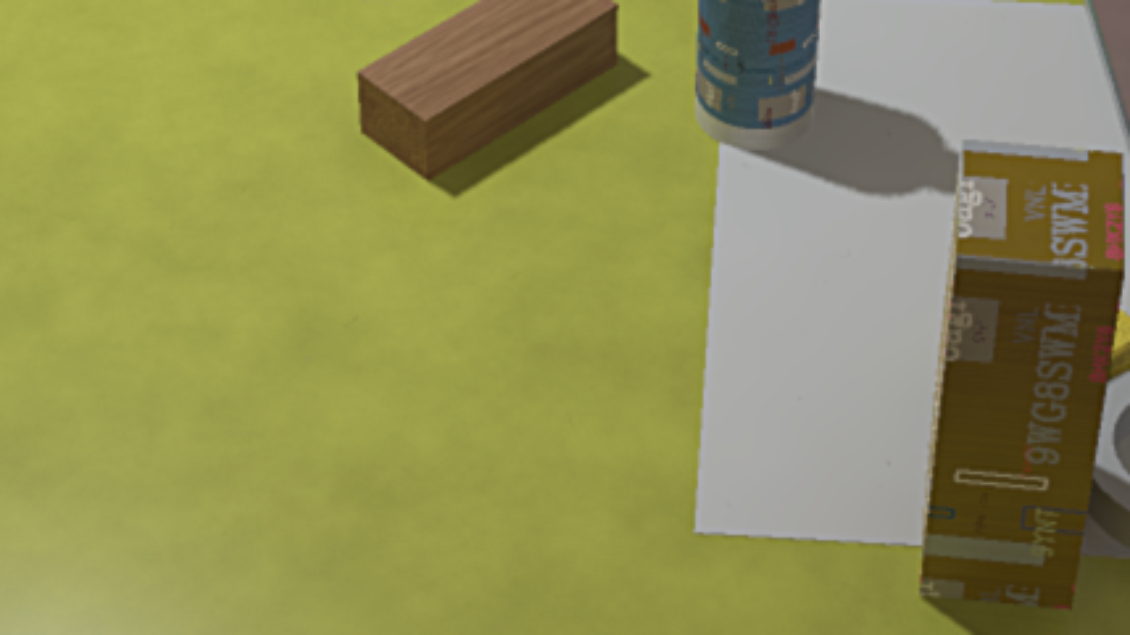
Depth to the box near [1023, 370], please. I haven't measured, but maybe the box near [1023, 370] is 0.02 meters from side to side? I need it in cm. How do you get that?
Physical span ≈ 7.1 cm
Edges: (940, 365), (1107, 383)
Span in the image = √((1107 − 940)² + (383 − 365)²) = 168 px
Focal length ≈ 3040 px
Depth = focal length × physical span ÷ span in the image = 3040 × 7.1 ÷ 168 = 128.5 cm
